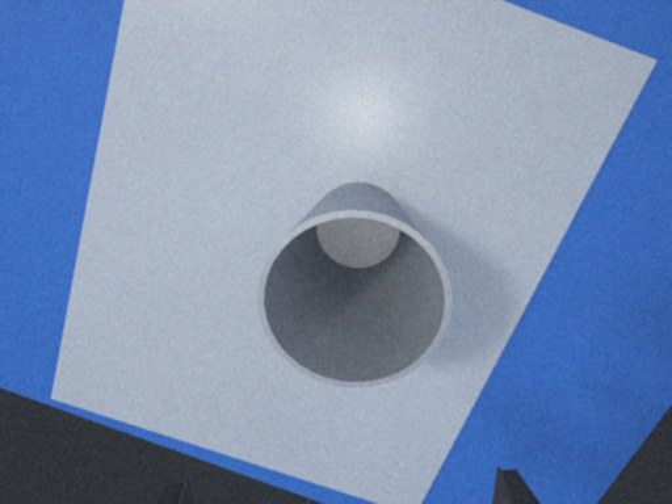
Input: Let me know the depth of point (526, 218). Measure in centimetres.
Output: 31.6 cm
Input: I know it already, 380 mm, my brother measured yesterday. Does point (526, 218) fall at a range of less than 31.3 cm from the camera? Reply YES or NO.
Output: NO
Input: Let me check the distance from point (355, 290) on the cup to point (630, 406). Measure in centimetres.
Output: 26.2 cm
